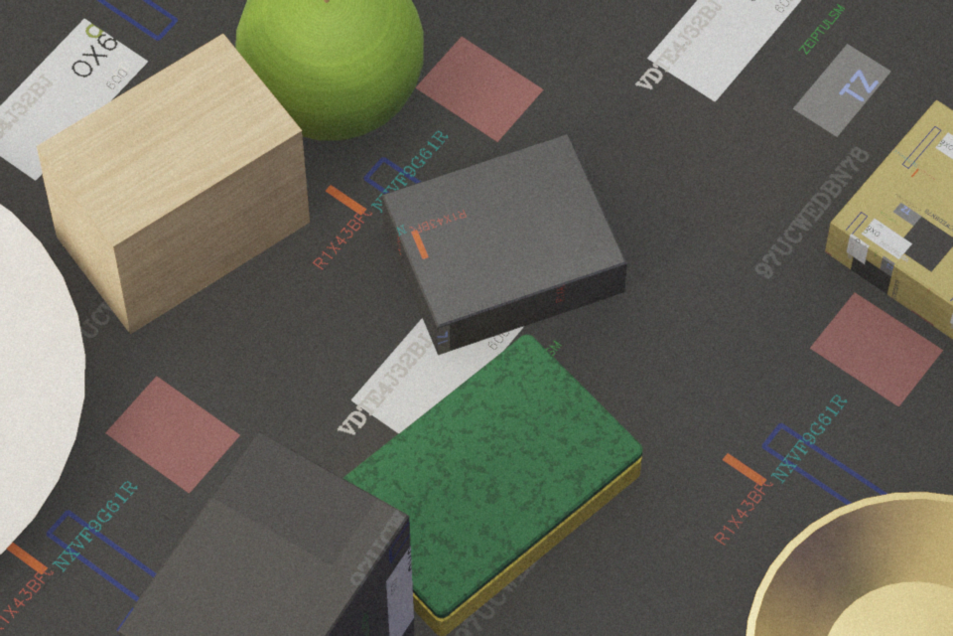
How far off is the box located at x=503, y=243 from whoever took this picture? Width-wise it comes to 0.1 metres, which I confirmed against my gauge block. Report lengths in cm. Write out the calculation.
True size ≈ 10.0 cm (from the question)
Opposite edges: (405, 276), (601, 210)
Apparent size = √((601 - 405)² + (276 - 210)²) = 207 px
Focal length ≈ 3430 px
Distance = focal length × true size / apparent size = 3430 × 10.0 / 207 = 165.7 cm
